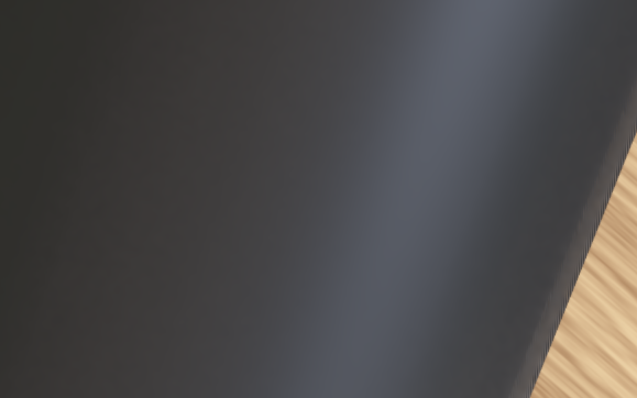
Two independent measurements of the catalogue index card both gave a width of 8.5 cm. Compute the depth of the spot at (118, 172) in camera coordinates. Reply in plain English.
Roughly 48 cm from the viewpoint.
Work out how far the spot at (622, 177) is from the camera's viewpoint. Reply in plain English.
Somewhere near 95.9 cm.
